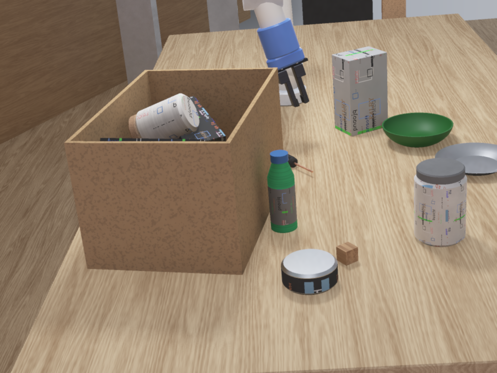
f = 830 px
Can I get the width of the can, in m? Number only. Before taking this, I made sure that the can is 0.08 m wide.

0.08

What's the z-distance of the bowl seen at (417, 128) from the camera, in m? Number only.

1.69

